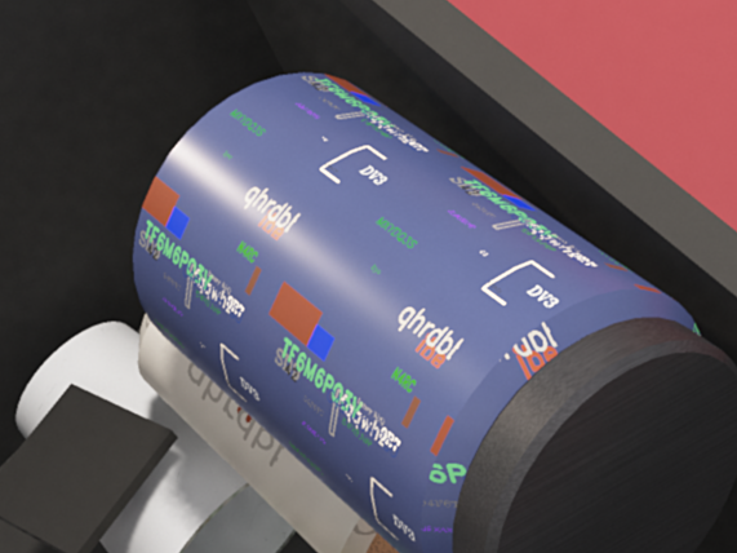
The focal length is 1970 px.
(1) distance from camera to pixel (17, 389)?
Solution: 27.7 inches
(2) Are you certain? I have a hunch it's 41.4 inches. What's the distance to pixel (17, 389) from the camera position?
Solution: 27.7 inches
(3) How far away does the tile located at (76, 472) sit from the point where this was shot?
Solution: 24.9 inches
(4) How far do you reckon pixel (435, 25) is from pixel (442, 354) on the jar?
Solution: 4.3 inches
